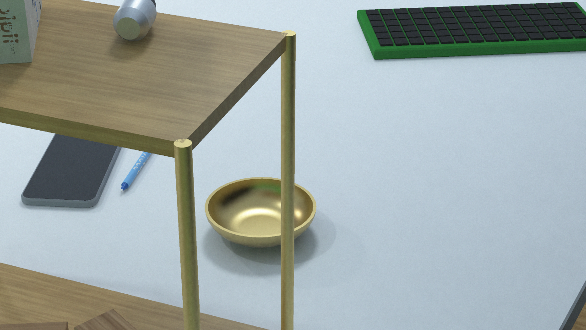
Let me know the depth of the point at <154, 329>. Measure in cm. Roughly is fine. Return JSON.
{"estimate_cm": 87}
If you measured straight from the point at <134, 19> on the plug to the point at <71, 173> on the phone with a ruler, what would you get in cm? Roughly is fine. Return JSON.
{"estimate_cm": 41}
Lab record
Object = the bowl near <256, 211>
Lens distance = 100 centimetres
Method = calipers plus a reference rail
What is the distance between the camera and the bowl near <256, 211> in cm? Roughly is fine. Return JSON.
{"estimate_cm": 100}
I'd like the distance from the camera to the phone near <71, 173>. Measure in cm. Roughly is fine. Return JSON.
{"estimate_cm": 105}
